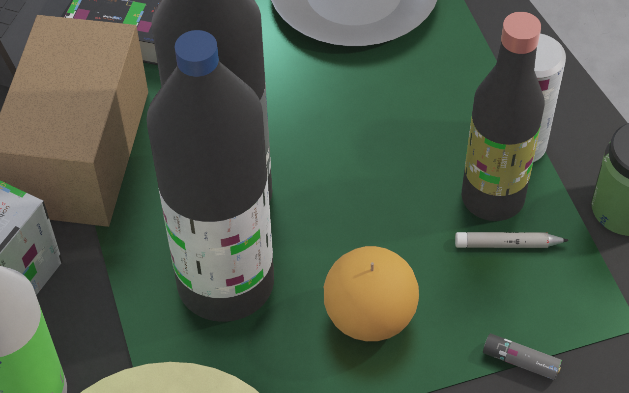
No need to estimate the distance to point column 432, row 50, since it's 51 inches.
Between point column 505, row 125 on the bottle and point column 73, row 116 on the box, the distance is 14.5 inches.
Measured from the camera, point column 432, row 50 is 51 inches away.
